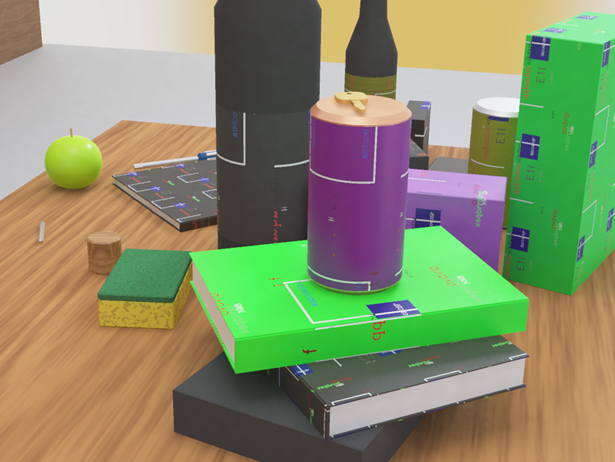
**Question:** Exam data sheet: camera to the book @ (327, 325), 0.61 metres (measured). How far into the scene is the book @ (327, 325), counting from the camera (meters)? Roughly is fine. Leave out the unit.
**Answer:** 0.61

